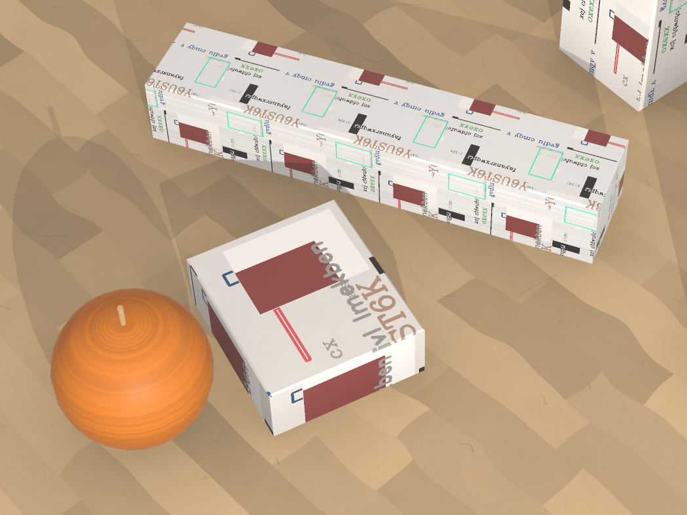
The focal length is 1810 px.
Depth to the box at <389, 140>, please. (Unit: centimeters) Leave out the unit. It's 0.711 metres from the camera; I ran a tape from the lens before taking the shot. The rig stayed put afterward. 71.1
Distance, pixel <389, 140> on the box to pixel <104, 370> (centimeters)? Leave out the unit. 15.8
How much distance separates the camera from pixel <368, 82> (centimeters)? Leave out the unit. 73.2
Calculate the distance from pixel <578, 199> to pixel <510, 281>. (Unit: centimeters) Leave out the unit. 4.3
